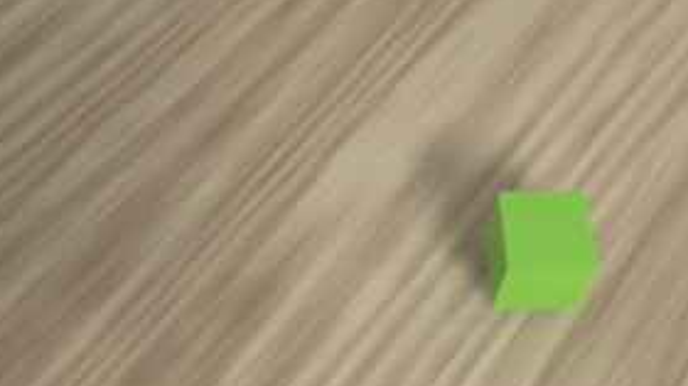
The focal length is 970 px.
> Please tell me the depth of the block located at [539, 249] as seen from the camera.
0.253 m.
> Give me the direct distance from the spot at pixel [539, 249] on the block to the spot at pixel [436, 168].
0.053 m.
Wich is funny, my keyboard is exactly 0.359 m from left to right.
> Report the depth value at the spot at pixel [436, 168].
0.295 m.
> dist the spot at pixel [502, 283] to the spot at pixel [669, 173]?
0.077 m.
